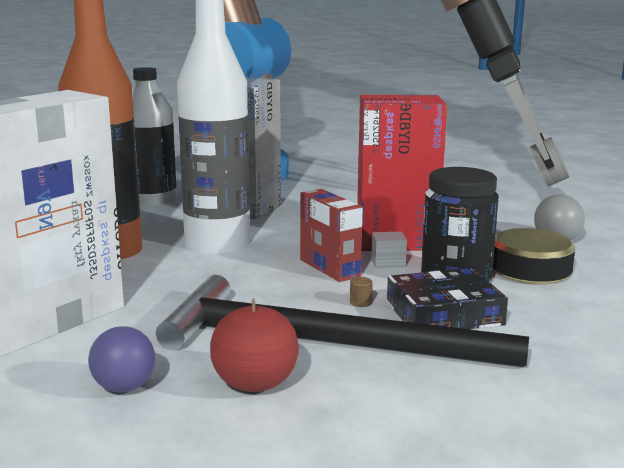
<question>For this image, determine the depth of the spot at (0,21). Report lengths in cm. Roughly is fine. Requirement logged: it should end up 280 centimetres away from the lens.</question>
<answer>360</answer>
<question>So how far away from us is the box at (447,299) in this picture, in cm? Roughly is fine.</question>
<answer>75</answer>
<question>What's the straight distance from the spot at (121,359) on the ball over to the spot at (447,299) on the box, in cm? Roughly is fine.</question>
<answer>29</answer>
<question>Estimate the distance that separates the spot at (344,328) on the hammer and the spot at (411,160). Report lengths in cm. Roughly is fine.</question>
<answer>27</answer>
